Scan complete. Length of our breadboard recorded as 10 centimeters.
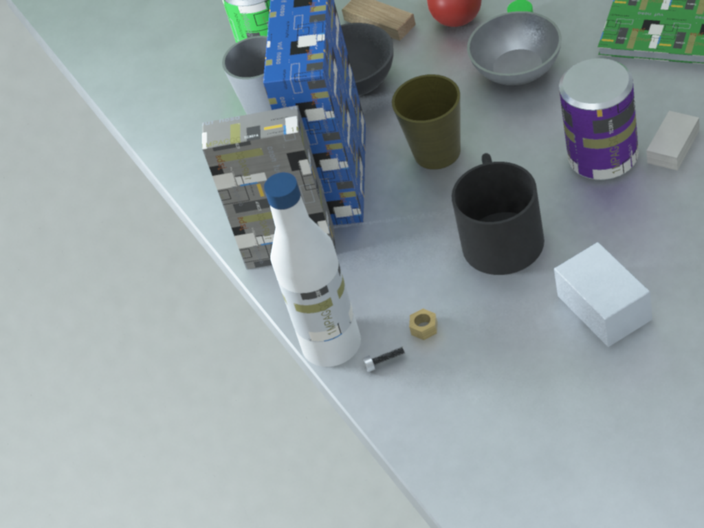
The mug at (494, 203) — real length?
It's about 13 centimeters long.
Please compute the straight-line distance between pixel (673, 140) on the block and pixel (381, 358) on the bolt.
I get 39 centimeters.
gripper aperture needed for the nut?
About 3 centimeters.
